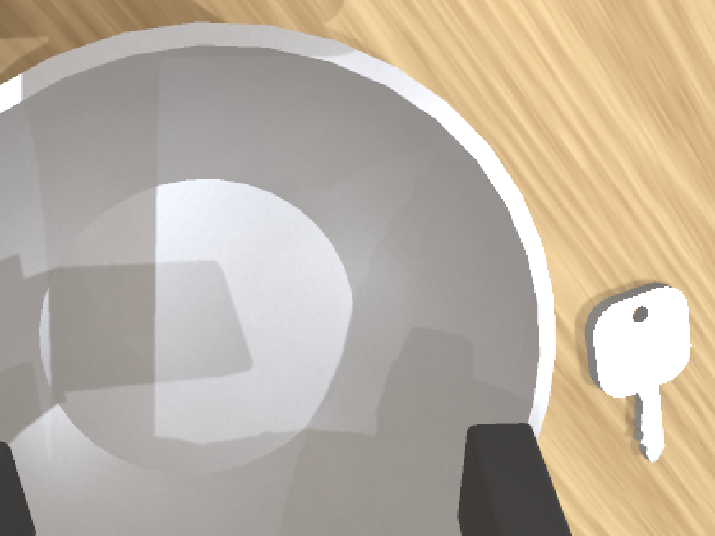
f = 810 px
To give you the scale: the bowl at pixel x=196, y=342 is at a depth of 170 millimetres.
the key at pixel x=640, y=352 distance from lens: 207 millimetres
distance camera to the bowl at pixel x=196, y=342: 170 millimetres
